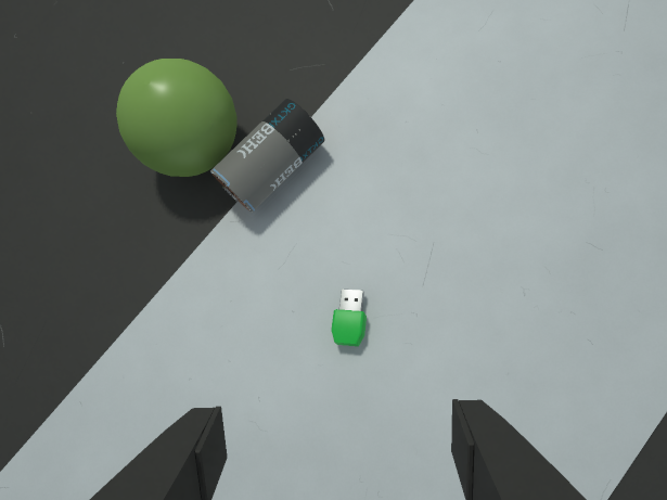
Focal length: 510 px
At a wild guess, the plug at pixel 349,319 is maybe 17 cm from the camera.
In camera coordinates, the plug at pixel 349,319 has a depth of 26.4 cm.
